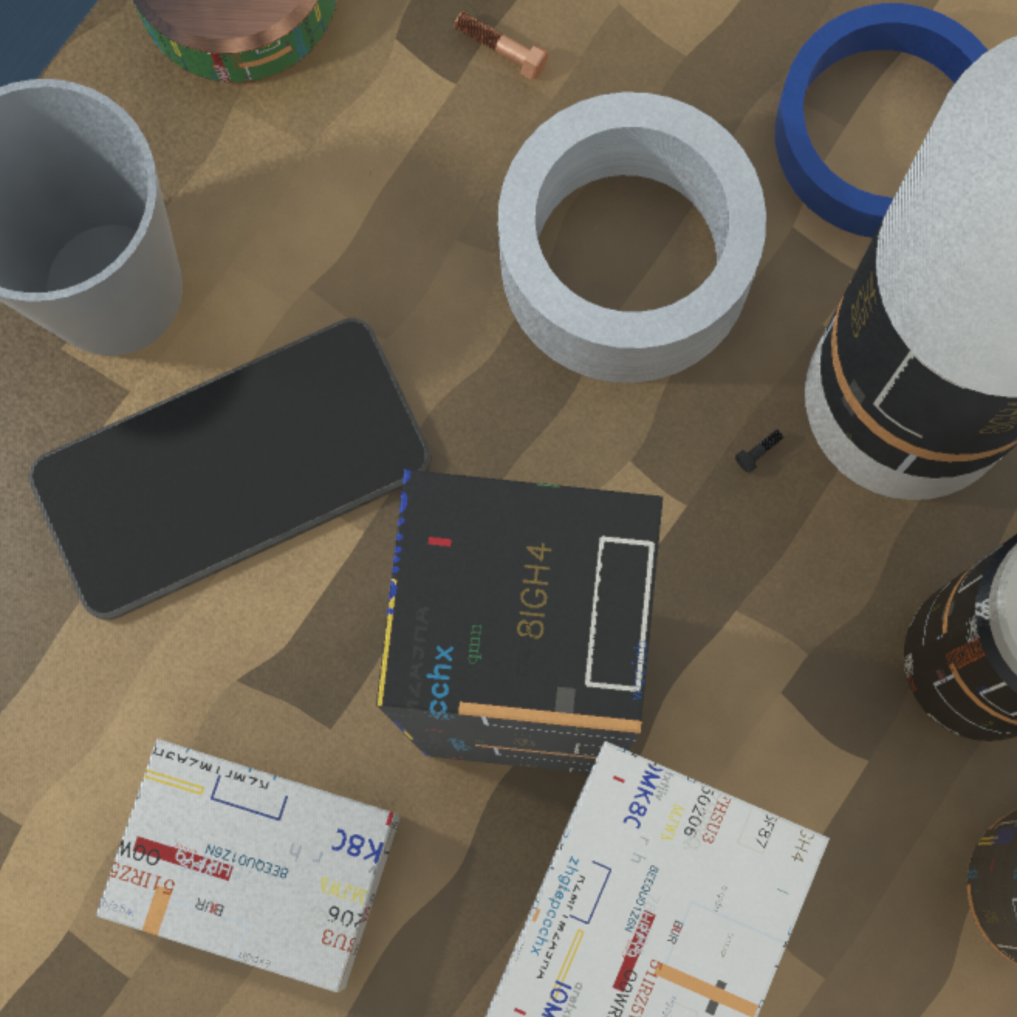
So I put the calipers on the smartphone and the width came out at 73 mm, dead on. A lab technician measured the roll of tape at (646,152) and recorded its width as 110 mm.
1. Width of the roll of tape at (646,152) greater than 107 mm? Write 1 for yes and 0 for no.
1
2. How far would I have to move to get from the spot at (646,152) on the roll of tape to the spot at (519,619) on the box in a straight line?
~313 mm
